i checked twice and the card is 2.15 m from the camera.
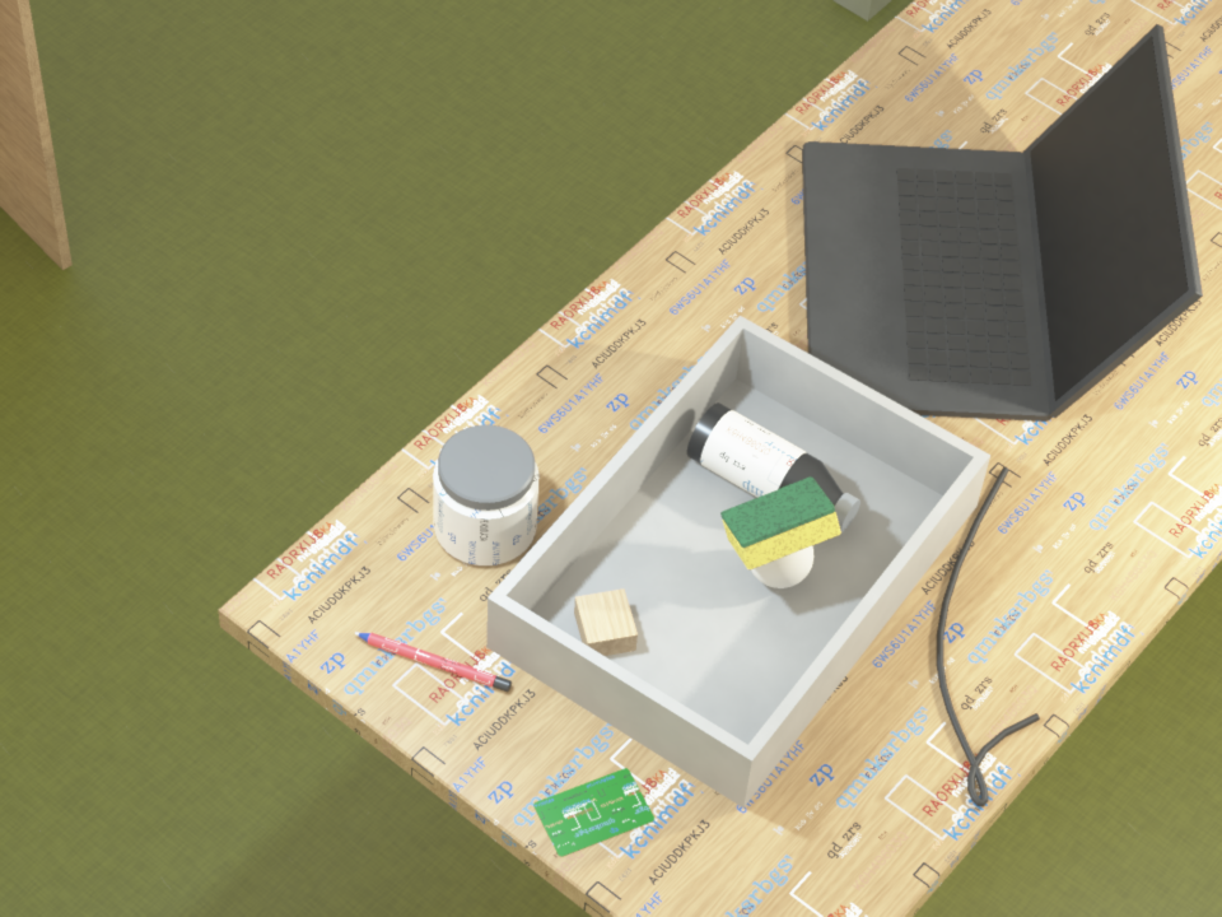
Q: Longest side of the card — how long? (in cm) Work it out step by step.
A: Distance ≈ 215.0 cm, as given
Edge pixels: (547, 830), (640, 793)
Apparent size = √((640 − 547)² + (830 − 793)²) = 100 px
Focal length ≈ 2710 px
True size = distance × apparent size / focal length = 215.0 × 100 / 2710 = 7.9 cm
